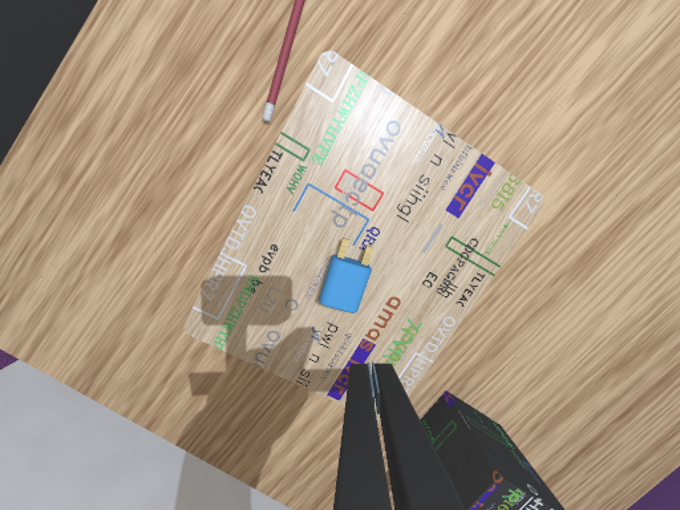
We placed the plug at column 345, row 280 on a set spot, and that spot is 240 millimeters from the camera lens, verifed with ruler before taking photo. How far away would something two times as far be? 480 millimeters
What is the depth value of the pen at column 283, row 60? 218 millimeters
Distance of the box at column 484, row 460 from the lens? 227 millimeters
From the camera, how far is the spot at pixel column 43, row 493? 383 millimeters
